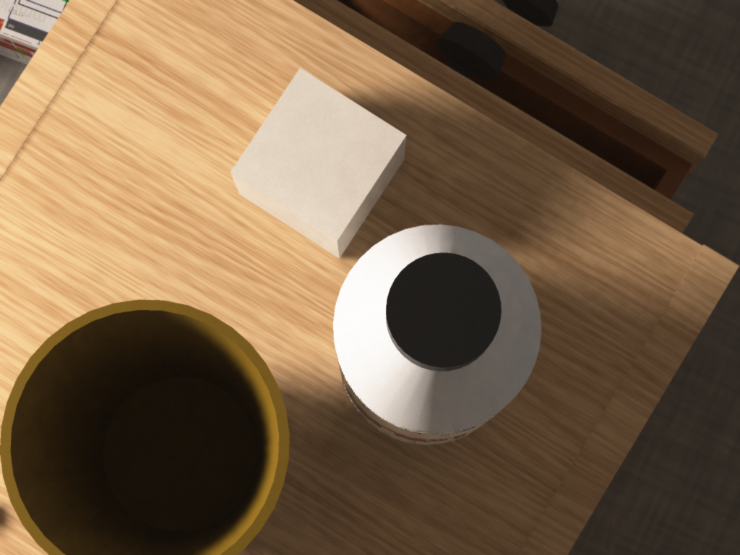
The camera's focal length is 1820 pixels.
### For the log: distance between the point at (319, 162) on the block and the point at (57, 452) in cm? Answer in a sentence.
I'd say 12.3cm.

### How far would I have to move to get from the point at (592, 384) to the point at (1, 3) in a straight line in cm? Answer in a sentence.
That's roughly 48.2cm.

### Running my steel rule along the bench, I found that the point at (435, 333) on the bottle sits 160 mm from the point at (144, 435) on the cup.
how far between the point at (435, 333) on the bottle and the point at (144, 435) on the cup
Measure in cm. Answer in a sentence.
The stated value is 16cm.

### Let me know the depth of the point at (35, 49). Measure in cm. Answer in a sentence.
It's 90.7cm away.

